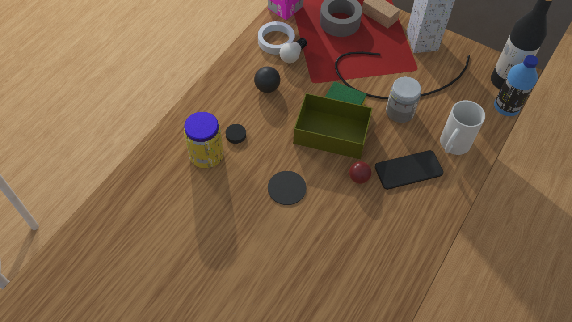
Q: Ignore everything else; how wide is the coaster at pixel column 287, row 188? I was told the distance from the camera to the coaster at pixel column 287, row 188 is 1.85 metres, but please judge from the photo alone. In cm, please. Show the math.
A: Depth ≈ 136.0 cm
Endpoints: (267, 188), (305, 188)
Size in the image = 305 - 267 = 38 px
Focal length ≈ 590 px
Real size = depth · size in the image / focal length = 136.0 · 38 / 590 = 8.8 cm
